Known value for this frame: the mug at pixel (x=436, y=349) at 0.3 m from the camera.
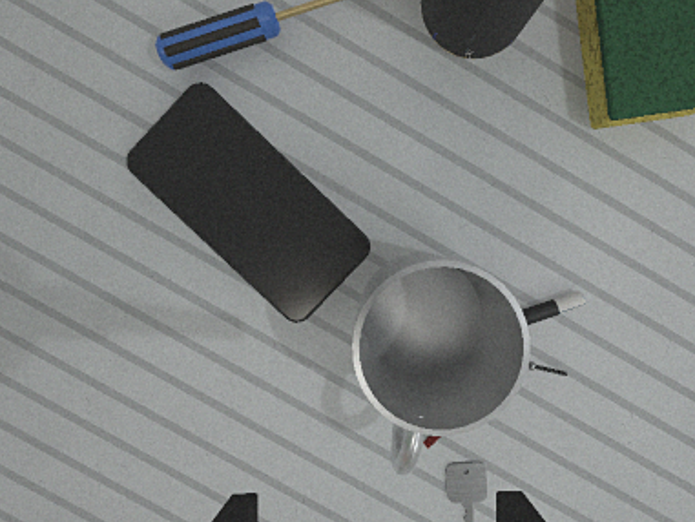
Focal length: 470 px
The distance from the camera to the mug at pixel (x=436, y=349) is 0.3 m.
